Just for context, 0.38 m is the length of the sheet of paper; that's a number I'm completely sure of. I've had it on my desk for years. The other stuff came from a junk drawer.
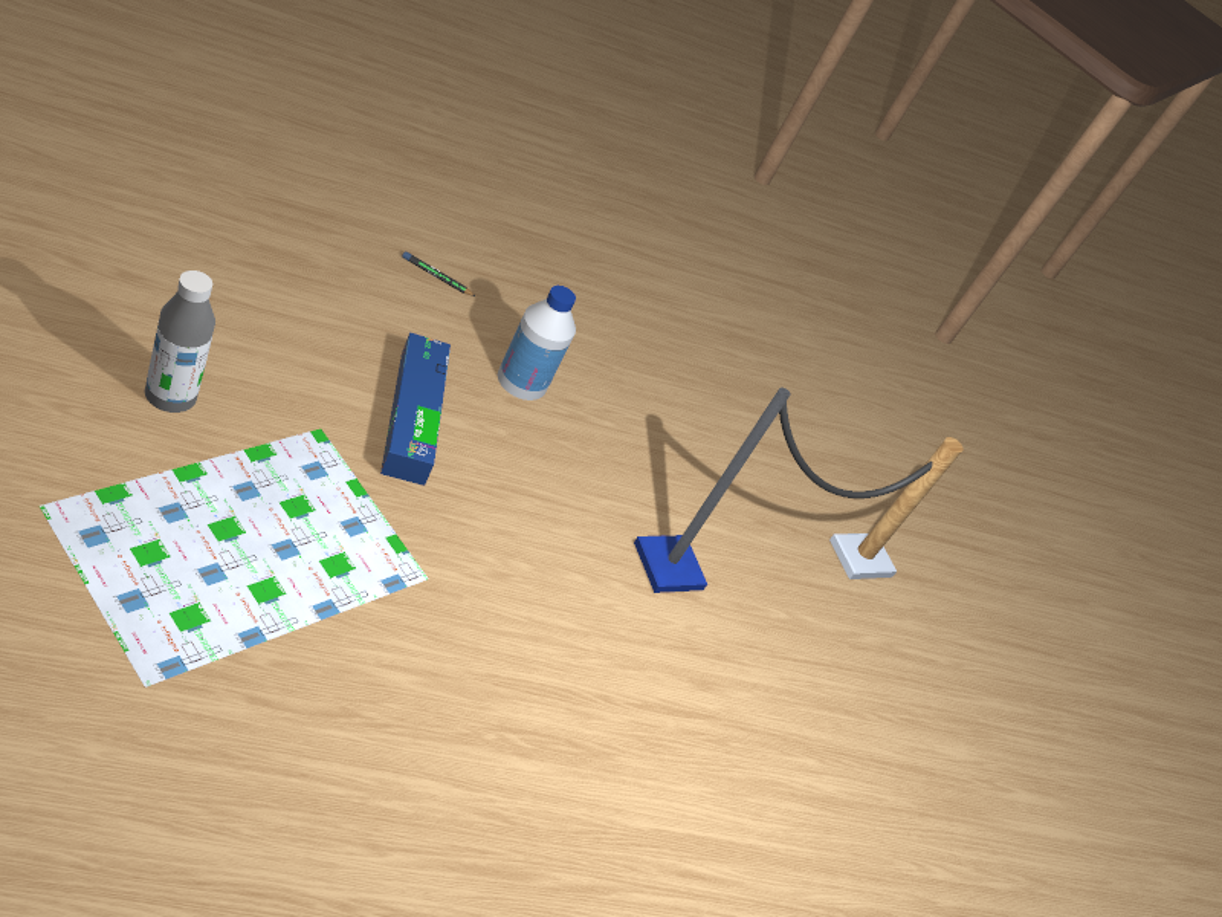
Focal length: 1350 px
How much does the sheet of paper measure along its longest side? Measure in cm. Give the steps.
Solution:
True span ~ 38.0 cm (given)
Answer: 38.0 cm
